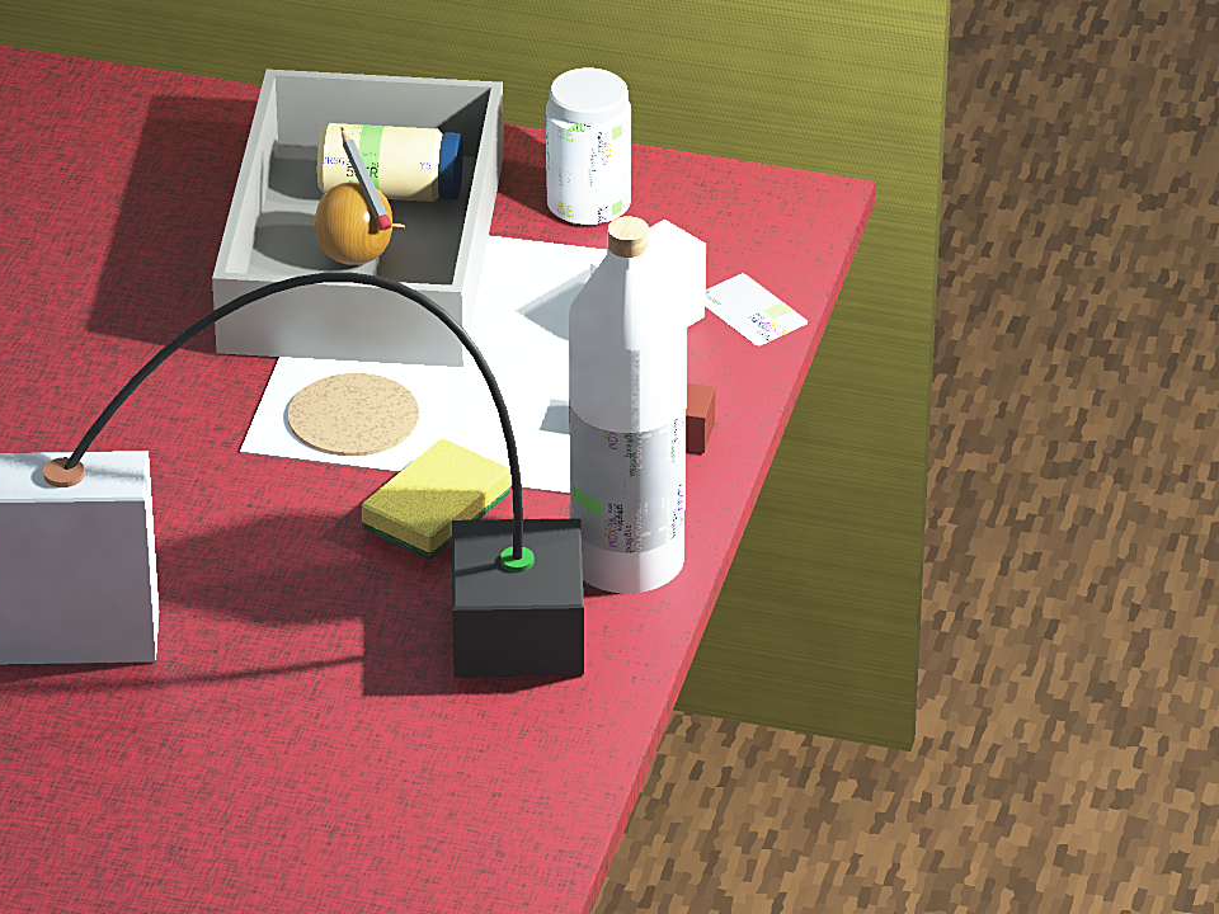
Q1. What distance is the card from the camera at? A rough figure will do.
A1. 14 feet

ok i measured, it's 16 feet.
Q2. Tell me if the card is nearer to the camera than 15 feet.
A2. No

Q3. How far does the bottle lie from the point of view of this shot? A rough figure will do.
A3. 15 feet

